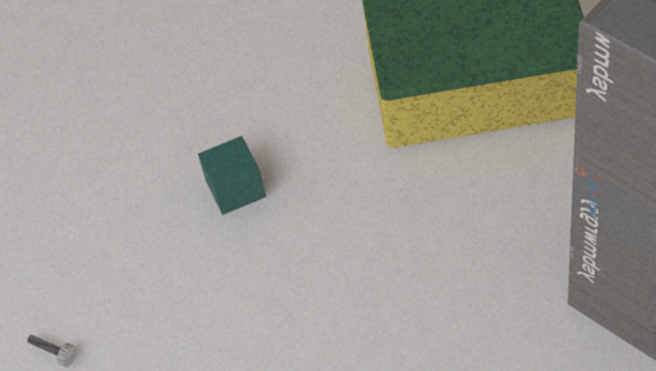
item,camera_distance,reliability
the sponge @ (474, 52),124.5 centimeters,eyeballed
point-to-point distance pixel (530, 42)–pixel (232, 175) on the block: 13.9 centimeters
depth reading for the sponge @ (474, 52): 65.2 centimeters
